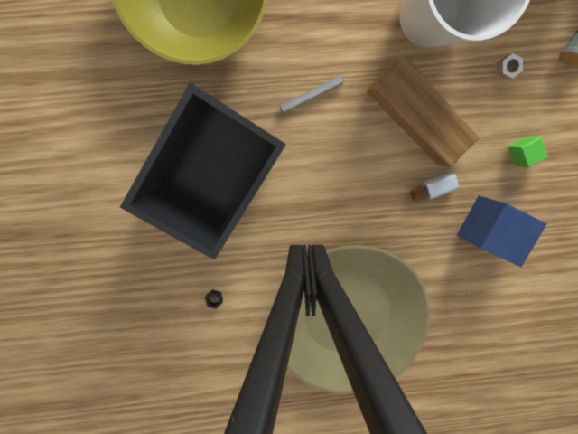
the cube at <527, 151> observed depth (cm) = 37.1
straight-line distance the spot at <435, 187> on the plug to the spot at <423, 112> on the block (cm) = 7.6
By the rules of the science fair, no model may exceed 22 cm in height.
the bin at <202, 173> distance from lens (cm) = 37
